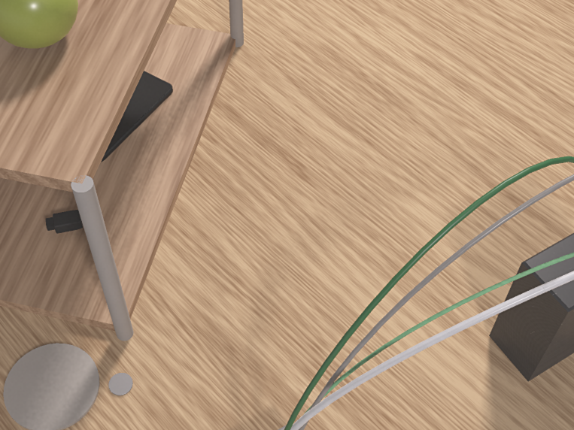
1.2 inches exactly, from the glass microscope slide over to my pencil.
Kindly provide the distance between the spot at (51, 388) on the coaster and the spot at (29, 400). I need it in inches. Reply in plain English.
The vector from the spot at (51, 388) on the coaster to the spot at (29, 400) has a length of 0.9 inches.

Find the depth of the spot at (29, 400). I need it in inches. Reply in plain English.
Seen from the camera, the spot at (29, 400) lies at a depth of 31 inches.

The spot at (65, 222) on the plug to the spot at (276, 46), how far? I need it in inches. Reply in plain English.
The distance from the spot at (65, 222) on the plug to the spot at (276, 46) is 14.9 inches.

